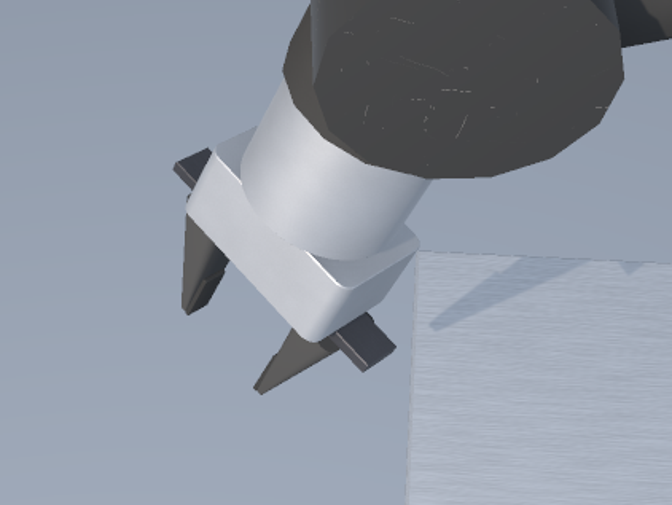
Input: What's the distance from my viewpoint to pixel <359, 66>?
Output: About 51.5 centimeters
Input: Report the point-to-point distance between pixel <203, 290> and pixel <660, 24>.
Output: About 27.6 centimeters
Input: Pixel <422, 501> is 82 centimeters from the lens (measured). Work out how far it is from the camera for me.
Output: 82 centimeters
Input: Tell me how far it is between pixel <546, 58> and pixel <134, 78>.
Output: About 149.8 centimeters
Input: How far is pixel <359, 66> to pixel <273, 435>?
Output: About 117 centimeters
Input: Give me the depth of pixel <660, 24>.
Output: About 52.9 centimeters
